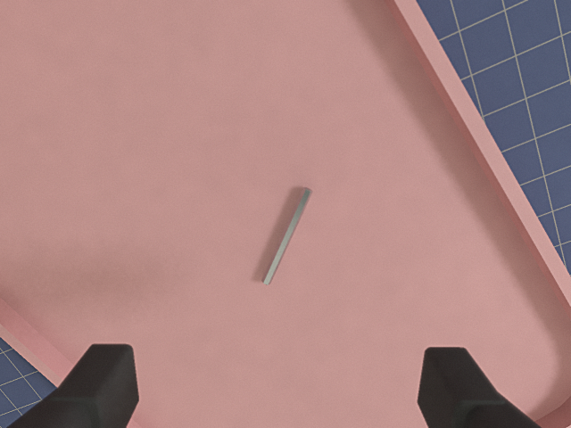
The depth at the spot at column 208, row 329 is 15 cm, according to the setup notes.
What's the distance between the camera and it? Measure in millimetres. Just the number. 150
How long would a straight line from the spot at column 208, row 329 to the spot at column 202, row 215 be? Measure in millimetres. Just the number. 49
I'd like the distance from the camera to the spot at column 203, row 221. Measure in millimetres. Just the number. 135
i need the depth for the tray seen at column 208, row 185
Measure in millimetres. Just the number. 131
